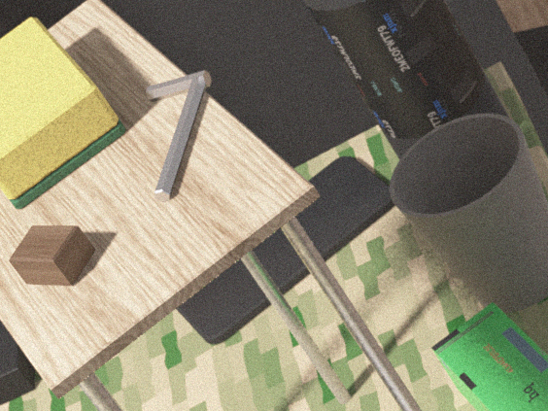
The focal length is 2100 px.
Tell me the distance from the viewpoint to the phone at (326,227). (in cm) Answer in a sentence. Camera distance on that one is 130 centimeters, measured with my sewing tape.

The depth is 130 centimeters.

